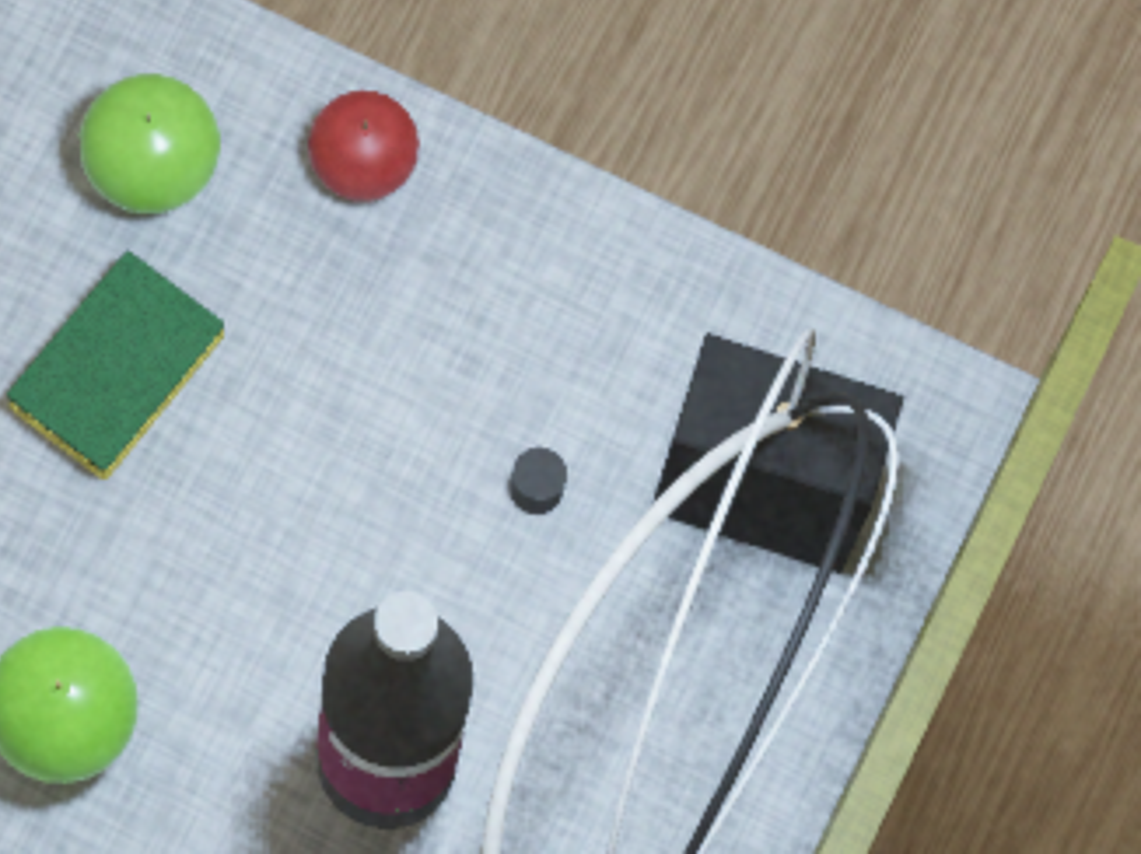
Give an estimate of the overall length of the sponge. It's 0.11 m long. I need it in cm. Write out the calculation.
True size ≈ 11.0 cm (from the question)
Answer: 11.0 cm
